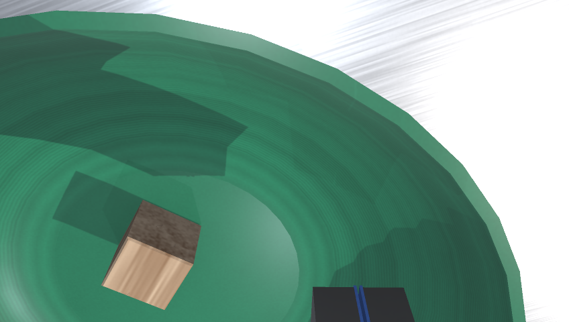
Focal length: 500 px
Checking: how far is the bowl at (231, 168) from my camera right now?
Looks like 14.8 centimeters.
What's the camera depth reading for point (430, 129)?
I'd say 14.9 centimeters.
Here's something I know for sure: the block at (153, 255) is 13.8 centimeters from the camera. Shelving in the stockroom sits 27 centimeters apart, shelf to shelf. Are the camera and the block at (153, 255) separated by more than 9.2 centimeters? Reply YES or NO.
YES
